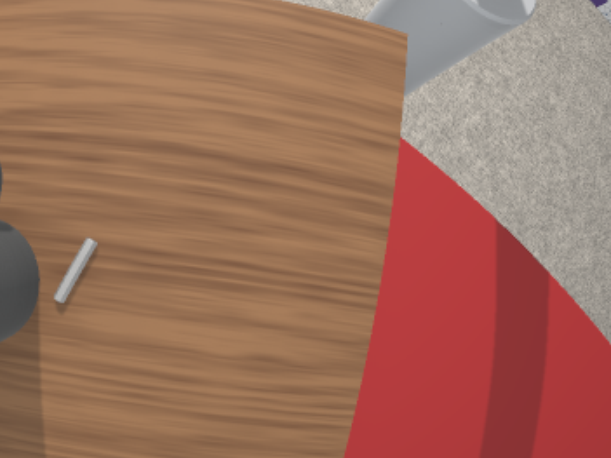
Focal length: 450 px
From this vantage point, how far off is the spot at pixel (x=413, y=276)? 0.28 metres
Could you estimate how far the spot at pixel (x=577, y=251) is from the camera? 1.38 metres
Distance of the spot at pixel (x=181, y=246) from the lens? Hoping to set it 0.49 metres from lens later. 0.25 metres
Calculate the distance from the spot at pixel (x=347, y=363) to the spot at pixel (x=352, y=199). 0.1 metres
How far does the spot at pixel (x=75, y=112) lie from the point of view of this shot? 0.23 metres
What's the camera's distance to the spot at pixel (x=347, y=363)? 0.27 metres
